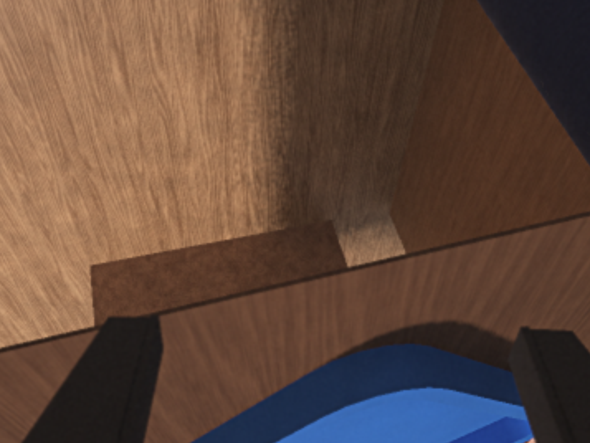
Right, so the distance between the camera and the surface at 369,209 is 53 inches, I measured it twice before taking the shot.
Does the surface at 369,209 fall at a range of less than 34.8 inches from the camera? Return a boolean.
False
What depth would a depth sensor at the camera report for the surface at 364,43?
~38.7 inches.
